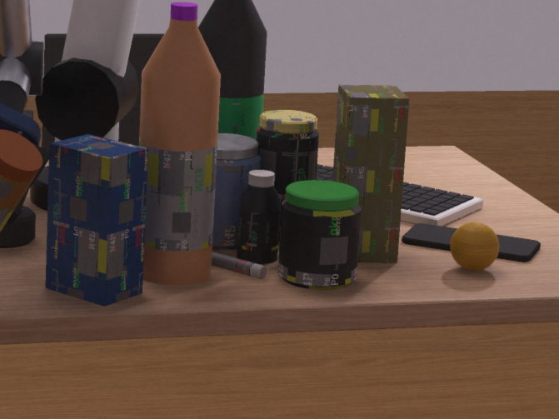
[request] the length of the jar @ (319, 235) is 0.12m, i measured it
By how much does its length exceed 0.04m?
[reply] 0.08m
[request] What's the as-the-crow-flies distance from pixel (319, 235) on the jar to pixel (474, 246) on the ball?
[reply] 0.2m
